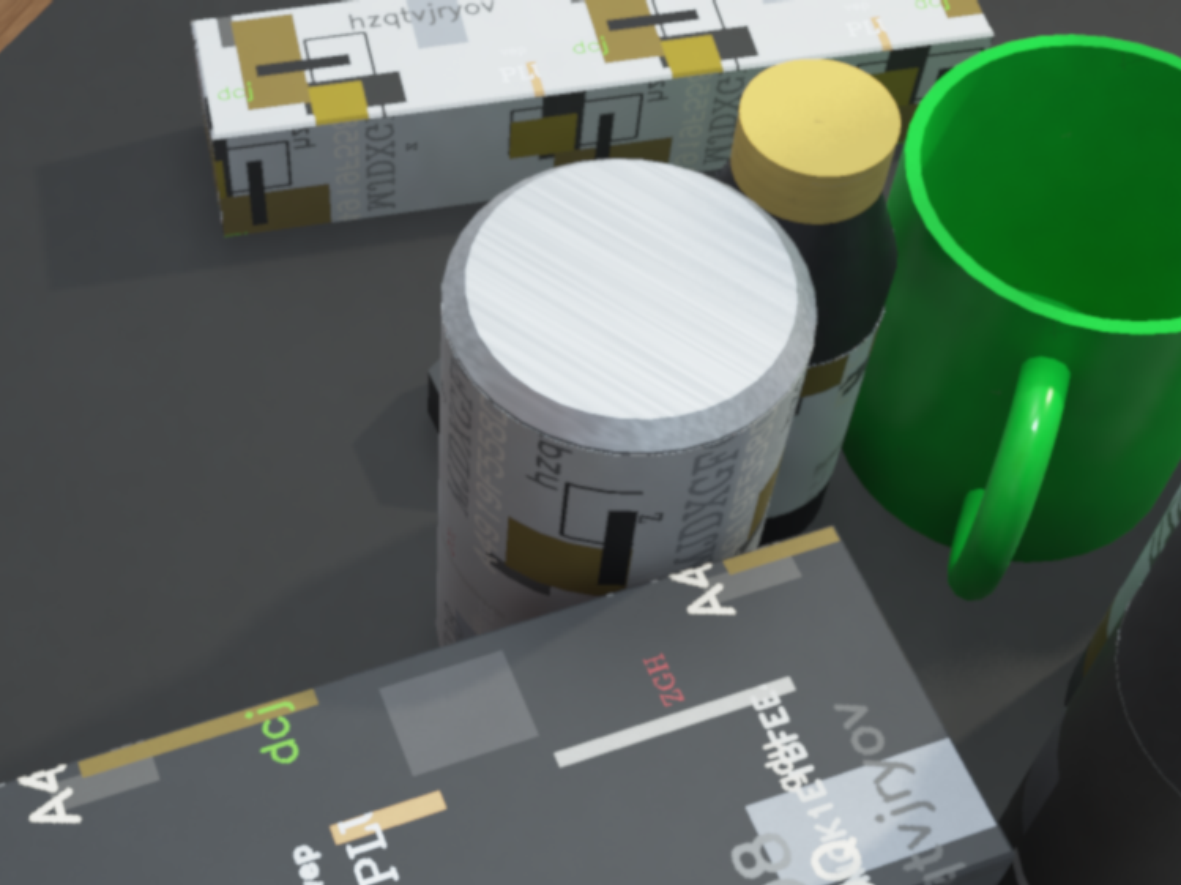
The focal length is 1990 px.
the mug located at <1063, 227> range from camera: 47.8 centimetres
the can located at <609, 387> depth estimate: 33.5 centimetres
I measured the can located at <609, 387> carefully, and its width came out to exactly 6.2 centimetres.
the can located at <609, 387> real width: 6.2 centimetres
